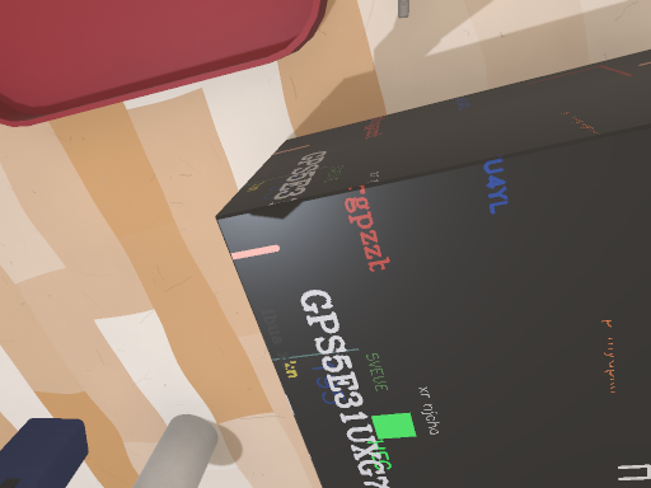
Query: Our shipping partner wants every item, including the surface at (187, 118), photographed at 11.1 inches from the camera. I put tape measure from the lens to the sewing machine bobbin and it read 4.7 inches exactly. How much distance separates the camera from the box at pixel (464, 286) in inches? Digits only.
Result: 5
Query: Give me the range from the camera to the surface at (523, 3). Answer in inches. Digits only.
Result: 6.7
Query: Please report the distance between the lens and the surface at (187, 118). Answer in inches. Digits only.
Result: 8.3
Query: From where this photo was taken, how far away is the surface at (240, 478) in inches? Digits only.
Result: 12.2
